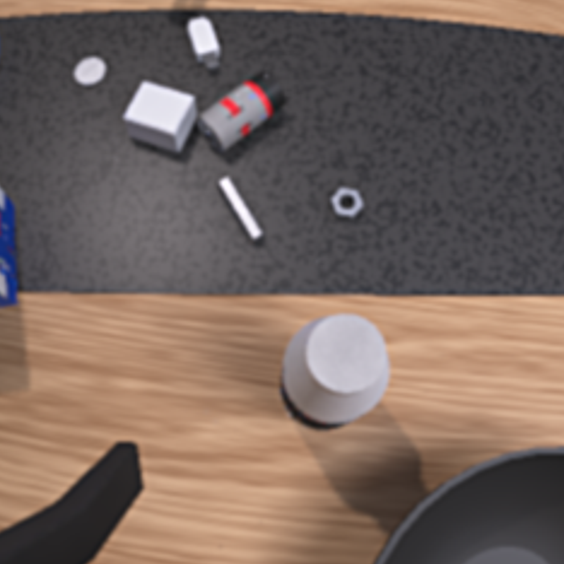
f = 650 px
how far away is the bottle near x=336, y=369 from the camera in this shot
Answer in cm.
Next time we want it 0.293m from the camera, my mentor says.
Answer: 23.9 centimeters
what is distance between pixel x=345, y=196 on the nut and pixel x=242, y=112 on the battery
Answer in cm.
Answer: 7.9 centimeters
